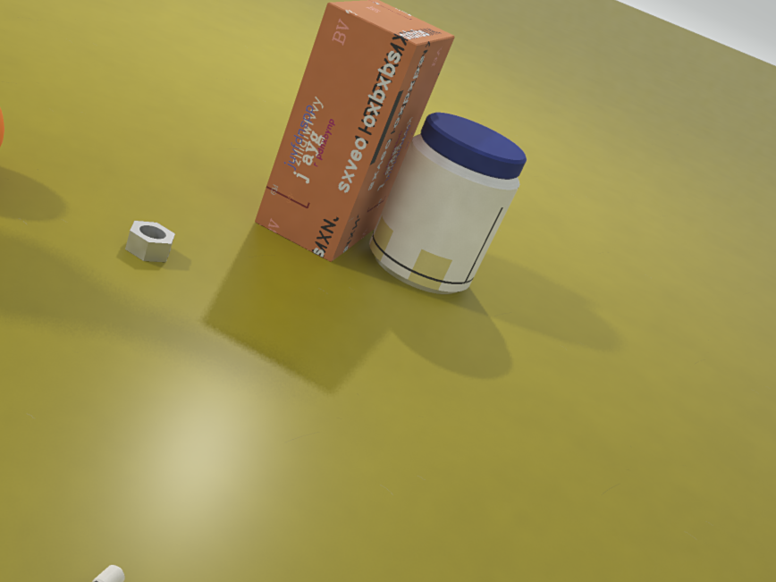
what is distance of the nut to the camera Approx. 51.6 cm
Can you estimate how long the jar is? Approx. 12.7 cm
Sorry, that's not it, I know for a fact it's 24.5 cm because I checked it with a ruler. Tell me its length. 24.5 cm
